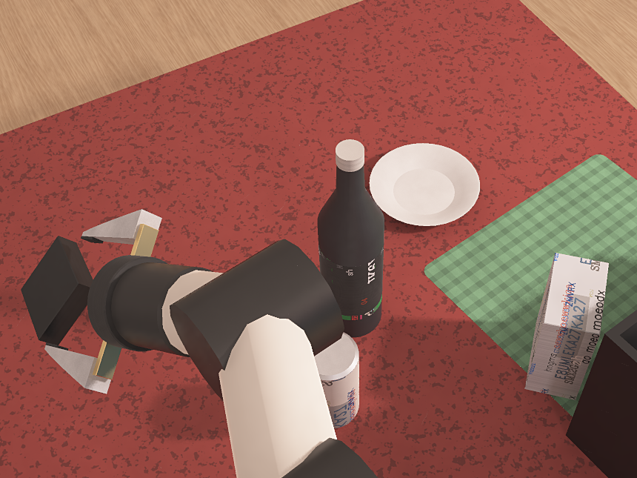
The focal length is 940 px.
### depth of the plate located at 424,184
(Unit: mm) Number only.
1334

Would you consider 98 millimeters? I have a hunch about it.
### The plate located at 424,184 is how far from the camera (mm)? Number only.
1334

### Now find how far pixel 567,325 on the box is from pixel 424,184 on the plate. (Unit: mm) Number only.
383

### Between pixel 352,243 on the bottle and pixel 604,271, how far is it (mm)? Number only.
286

